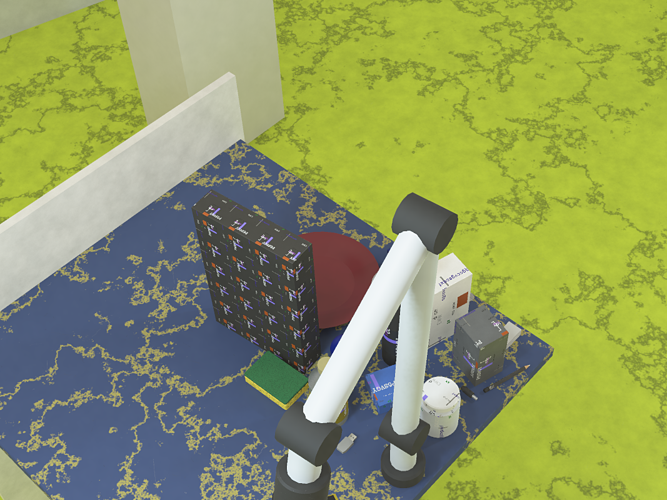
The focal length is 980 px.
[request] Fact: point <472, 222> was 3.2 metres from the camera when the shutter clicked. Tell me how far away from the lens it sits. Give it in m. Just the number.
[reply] 3.2
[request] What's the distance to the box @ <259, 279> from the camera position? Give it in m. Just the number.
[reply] 1.71
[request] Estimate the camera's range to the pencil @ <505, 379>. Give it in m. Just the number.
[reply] 1.82
